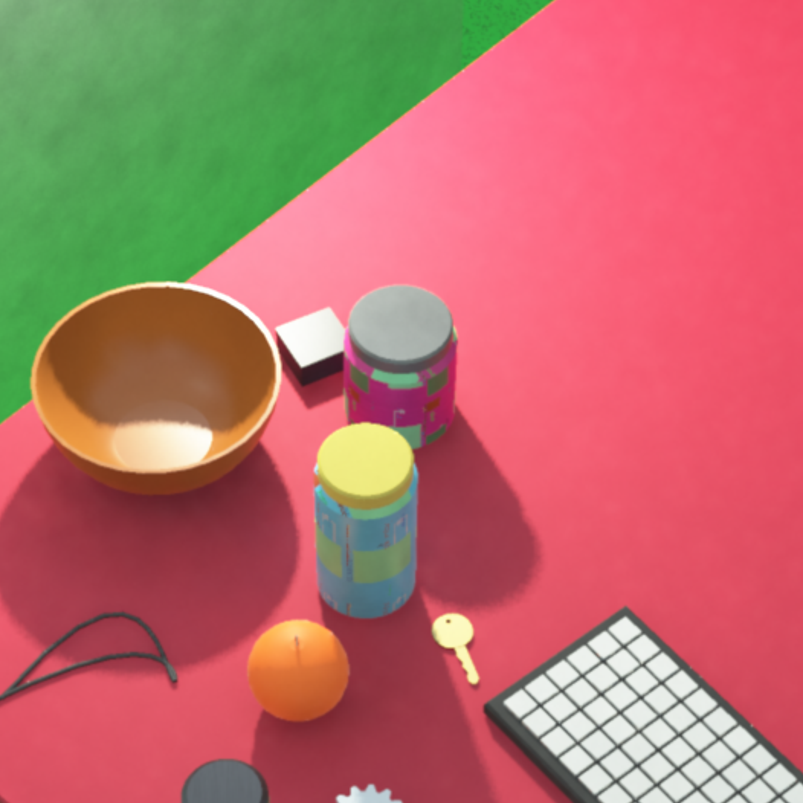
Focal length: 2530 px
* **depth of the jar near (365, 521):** 1.67 m
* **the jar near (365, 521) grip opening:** 0.07 m
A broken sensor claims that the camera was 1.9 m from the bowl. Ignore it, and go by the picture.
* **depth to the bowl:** 1.88 m
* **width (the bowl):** 0.18 m
